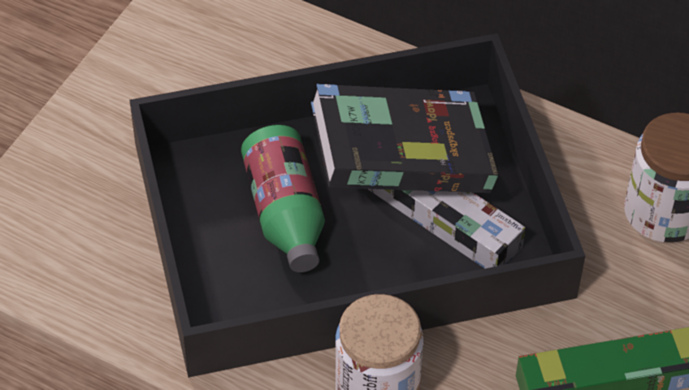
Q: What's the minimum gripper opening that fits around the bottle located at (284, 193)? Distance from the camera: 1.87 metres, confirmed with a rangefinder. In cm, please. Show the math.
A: Distance from the camera: about 187.0 cm (from the question)
Edges: (256, 207), (315, 190)
Apparent size = sqrt((315 - 256)^2 + (207 - 190)^2) = 61 px
Focal length: about 1840 px
Real size = distance from the camera * apparent size / focal length = 187.0 * 61 / 1840 = 6.2 cm
